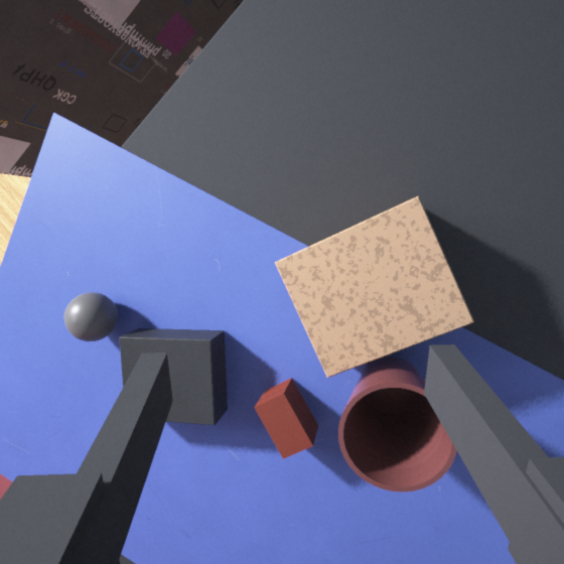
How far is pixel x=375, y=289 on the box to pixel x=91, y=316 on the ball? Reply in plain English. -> Around 0.214 metres.
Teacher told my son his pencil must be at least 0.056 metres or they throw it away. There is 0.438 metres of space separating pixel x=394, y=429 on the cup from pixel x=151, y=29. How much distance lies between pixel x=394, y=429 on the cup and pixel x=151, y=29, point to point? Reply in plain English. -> The answer is 0.438 metres.
